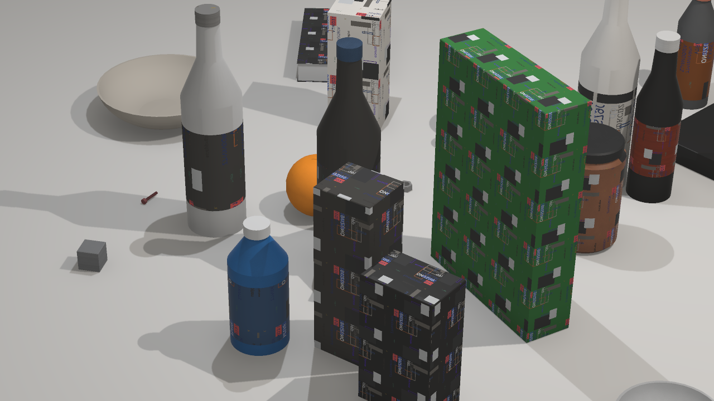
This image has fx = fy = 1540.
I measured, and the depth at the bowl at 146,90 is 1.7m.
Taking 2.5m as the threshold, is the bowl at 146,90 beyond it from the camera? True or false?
False
